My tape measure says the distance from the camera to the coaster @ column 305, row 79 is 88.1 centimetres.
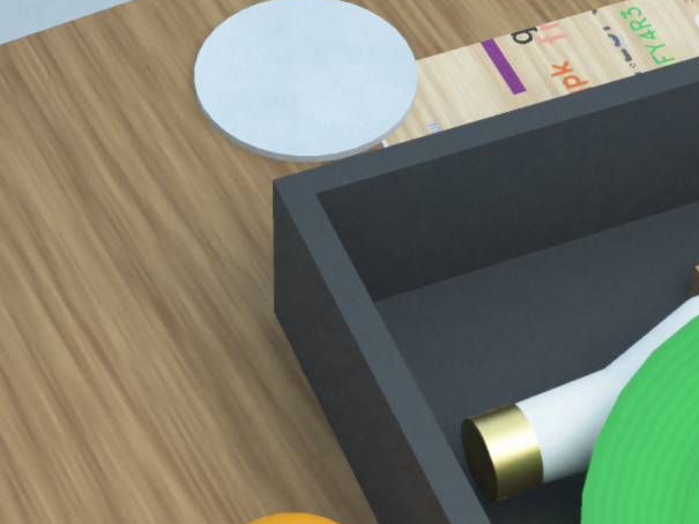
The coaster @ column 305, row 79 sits 88.1 centimetres from the camera.
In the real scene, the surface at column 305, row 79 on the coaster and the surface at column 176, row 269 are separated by 10.9 centimetres, point to point.
